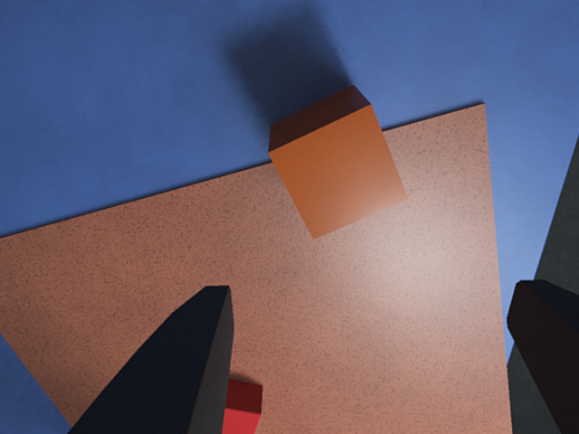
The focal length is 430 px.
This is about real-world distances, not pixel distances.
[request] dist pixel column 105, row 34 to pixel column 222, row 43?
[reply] approx. 2.6 inches
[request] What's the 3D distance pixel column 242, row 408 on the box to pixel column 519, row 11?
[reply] approx. 13.2 inches
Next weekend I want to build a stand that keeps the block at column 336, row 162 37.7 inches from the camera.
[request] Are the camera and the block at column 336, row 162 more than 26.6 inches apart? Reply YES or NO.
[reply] NO
